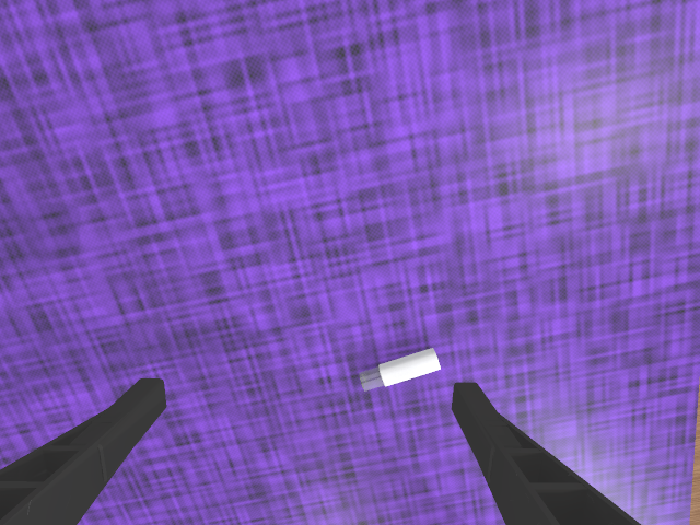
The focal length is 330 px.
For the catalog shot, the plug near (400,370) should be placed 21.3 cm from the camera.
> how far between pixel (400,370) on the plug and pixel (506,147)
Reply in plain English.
As the crow flies, pixel (400,370) on the plug to pixel (506,147) is 16.2 cm.
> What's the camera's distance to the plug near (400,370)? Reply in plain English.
The plug near (400,370) is at a depth of 22.7 cm.
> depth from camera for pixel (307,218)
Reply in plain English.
Seen from the camera, pixel (307,218) lies at a depth of 21.2 cm.
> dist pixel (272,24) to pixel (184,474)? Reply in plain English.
The vector from pixel (272,24) to pixel (184,474) has a length of 32.5 cm.
